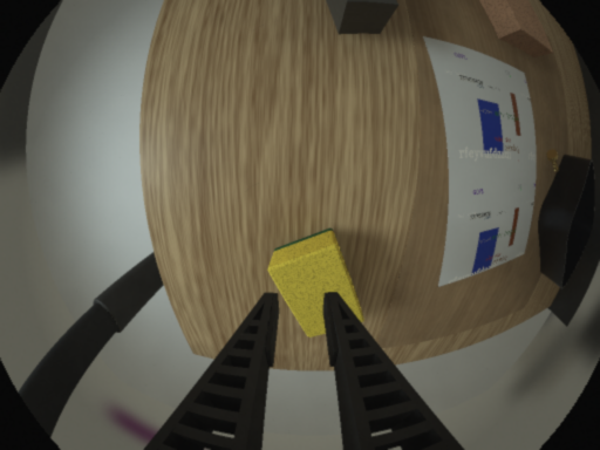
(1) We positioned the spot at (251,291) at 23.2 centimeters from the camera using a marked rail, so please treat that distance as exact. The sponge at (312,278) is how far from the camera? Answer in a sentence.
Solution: It's 17.3 centimeters away.
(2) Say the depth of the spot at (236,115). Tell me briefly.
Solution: Depth: 16.9 centimeters.
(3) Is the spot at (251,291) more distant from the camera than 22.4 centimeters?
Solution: yep
